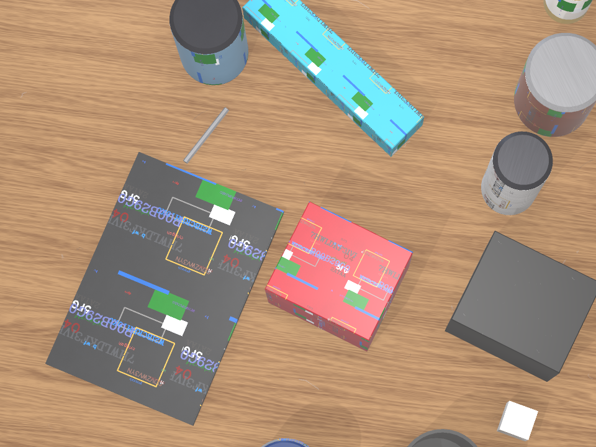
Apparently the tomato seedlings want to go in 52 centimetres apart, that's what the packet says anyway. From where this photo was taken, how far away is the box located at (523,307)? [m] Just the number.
1.58

